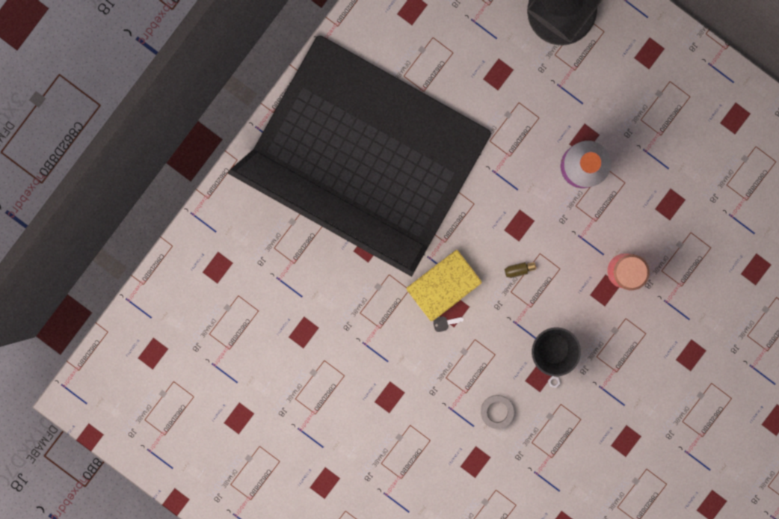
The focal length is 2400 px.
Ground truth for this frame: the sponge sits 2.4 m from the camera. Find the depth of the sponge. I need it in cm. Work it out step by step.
Distance: about 240.0 cm (given)
Answer: 240.0 cm
